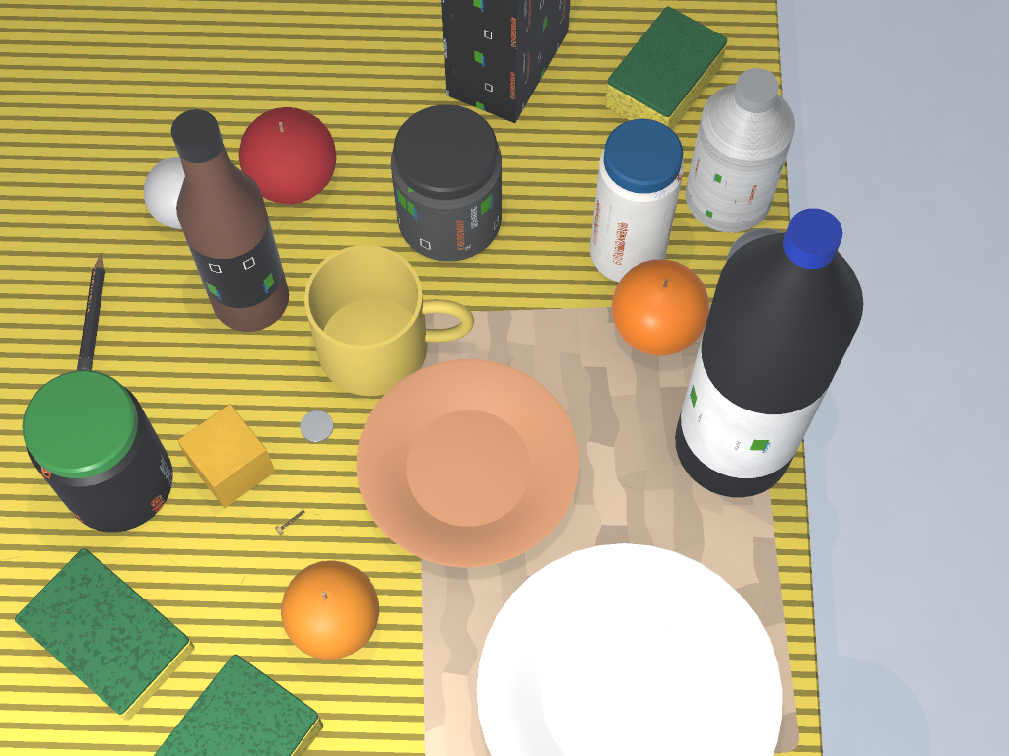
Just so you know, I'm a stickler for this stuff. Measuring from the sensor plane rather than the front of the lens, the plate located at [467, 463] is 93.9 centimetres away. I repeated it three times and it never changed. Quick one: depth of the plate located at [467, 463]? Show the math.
Distance from the camera: about 93.9 cm (given)
So the depth is 93.9 cm.
